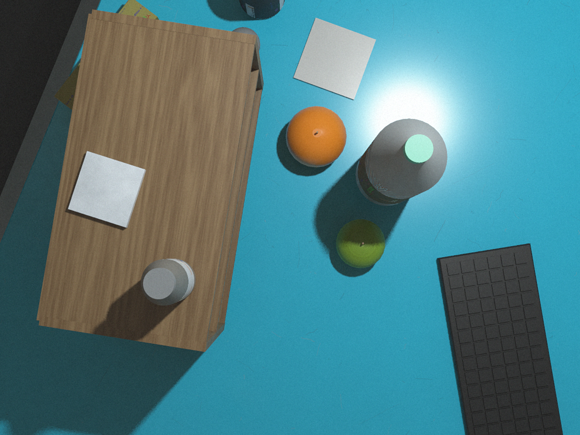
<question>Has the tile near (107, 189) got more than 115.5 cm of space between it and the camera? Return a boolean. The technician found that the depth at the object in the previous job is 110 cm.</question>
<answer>False</answer>
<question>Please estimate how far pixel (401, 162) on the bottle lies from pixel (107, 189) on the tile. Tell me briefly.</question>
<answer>It's about 32.2 cm.</answer>
